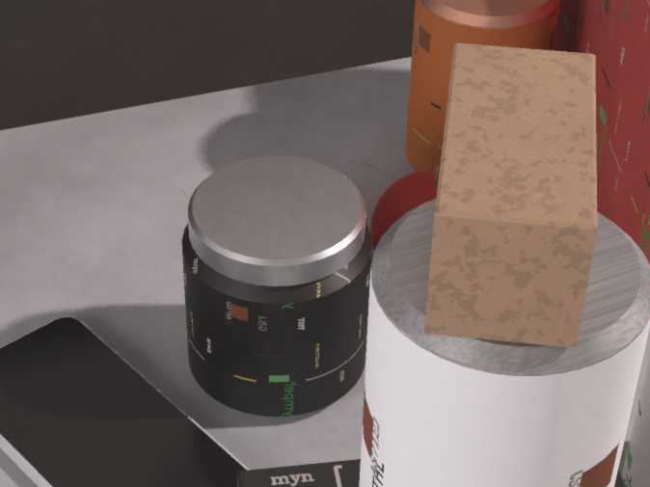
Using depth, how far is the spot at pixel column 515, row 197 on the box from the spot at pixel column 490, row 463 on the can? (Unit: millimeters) 69
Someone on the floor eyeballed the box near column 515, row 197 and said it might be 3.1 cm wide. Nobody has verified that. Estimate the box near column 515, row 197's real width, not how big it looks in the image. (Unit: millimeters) 33
